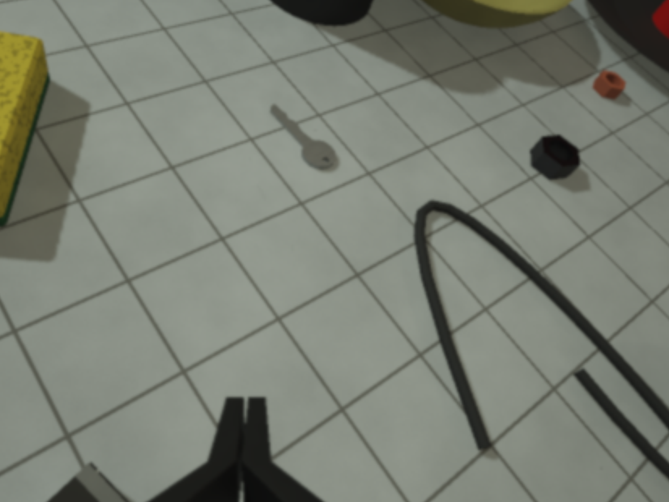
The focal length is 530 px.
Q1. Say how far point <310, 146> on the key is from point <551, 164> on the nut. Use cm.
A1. It's about 15.6 cm.

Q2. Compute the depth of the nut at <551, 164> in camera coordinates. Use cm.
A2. It's roughly 35 cm from the lens.

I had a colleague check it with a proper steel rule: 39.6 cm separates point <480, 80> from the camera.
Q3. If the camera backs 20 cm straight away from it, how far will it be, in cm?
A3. That comes to 59.6 cm.

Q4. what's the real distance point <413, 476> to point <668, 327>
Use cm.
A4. Straight line: 18.7 cm.

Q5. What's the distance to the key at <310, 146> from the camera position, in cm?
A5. It's 30.8 cm away.

